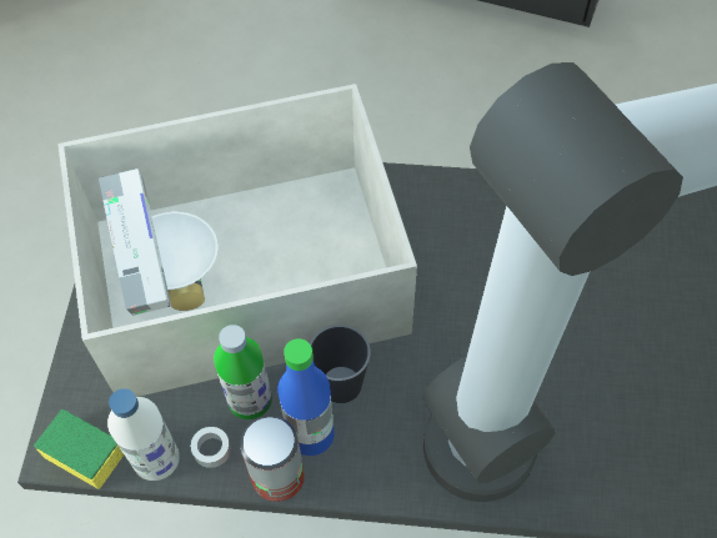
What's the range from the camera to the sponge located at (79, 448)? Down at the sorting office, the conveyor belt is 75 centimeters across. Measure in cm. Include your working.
Actual span ≈ 9.7 cm
Opposite edges: (46, 428), (113, 467)
Span in pixels = sqrt((113 - 46)^2 + (467 - 428)^2) = 78 px
Focal length ≈ 920 px
Depth = focal length * actual span / span in pixels = 920 * 9.7 / 78 = 114.4 cm
